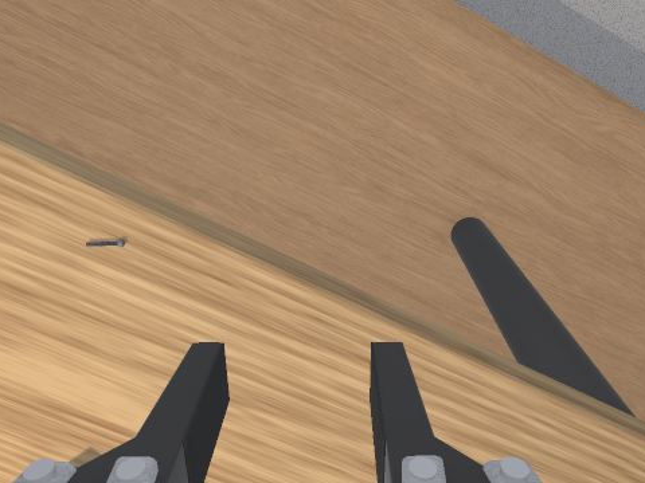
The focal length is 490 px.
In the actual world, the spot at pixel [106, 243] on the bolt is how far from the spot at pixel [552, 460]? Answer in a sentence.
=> It comes to 377 mm.
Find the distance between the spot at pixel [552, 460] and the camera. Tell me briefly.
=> Looks like 386 mm.
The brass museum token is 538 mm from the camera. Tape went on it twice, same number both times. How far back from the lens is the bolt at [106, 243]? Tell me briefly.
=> Looks like 331 mm.
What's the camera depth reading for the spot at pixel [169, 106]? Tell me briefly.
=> Approximately 1120 mm.
